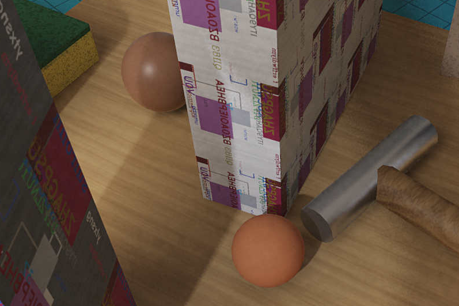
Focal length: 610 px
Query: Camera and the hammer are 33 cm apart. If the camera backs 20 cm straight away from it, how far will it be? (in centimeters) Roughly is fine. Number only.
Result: 53
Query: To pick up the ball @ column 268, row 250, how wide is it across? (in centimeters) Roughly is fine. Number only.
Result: 4
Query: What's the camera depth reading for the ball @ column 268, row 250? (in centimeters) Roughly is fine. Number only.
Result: 31
